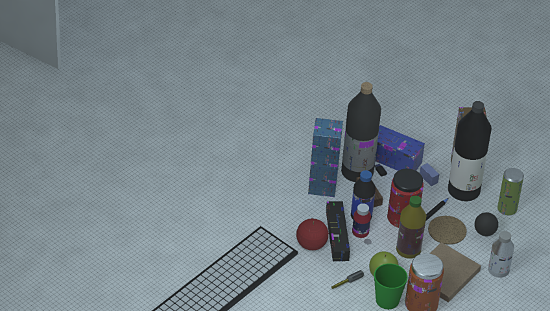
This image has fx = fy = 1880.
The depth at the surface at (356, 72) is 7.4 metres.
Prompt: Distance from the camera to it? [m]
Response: Seen from the camera, the surface at (356, 72) lies at a depth of 7.4 metres.

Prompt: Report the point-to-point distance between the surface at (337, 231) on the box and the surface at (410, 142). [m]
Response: Taking depth into account, the surface at (337, 231) on the box and the surface at (410, 142) are 0.51 metres apart.

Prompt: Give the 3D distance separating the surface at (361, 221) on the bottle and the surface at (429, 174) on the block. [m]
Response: The direct distance between the surface at (361, 221) on the bottle and the surface at (429, 174) on the block works out to 0.39 metres.

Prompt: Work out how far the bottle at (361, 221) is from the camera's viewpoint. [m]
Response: The distance between the lens and the bottle at (361, 221) is 6.71 metres.

